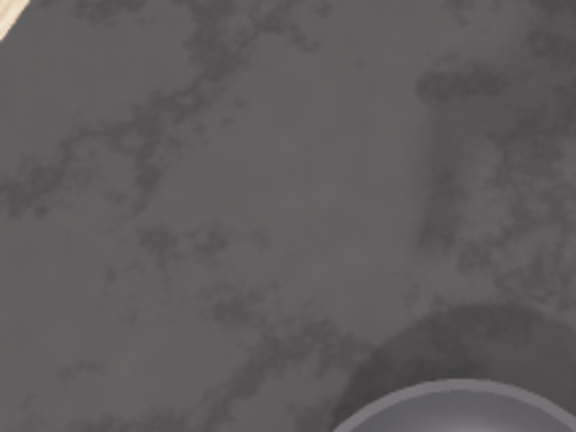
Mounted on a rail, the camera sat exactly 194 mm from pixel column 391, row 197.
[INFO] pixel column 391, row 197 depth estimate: 194 mm
